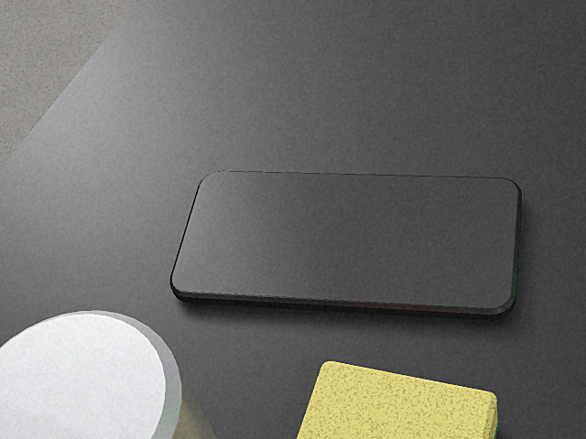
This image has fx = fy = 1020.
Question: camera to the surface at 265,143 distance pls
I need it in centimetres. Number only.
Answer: 52.1

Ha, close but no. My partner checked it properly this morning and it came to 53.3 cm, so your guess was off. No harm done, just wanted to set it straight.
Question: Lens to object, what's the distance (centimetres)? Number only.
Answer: 53.3

